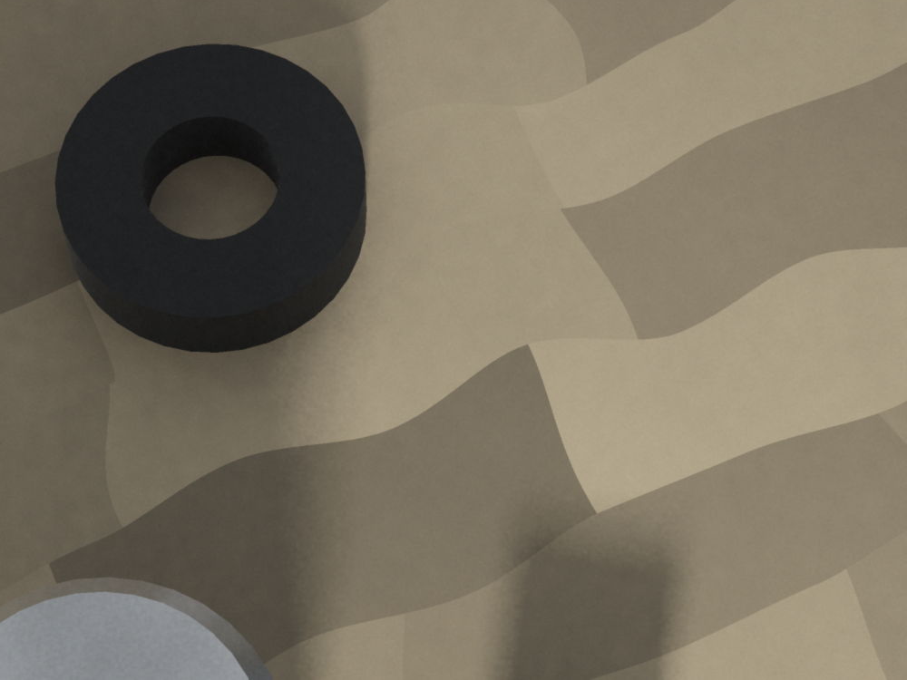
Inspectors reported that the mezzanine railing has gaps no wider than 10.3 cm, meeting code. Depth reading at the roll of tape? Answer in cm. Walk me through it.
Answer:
True size: about 7.0 cm
Endpoints: (65, 237), (363, 158)
Apparent size = sqrt((363 - 65)^2 + (237 - 158)^2) = 308 px
Focal length: about 2580 px
Distance from the camera = focal length * true size / apparent size = 2580 * 7.0 / 308 = 58.6 cm
